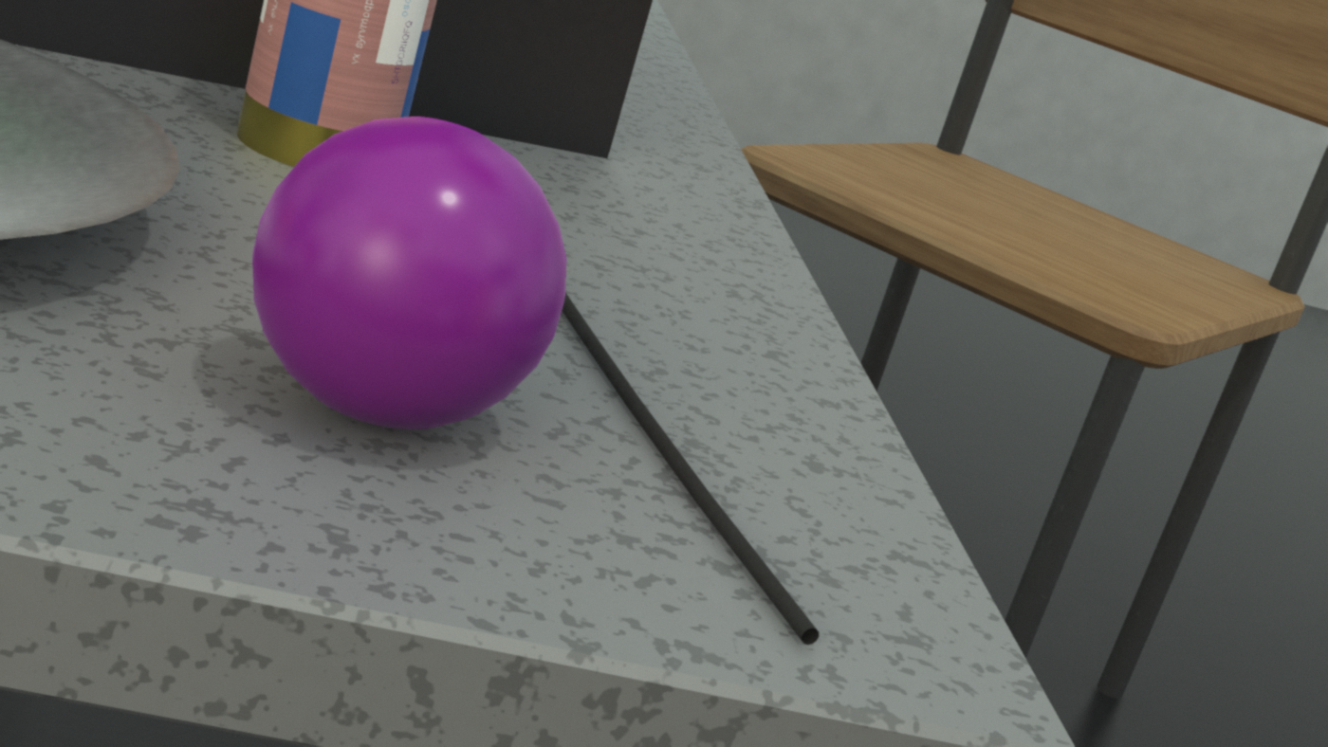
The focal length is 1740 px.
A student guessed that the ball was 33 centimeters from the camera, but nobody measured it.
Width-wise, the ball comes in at 6.4 centimeters.
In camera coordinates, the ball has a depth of 34.1 centimeters.
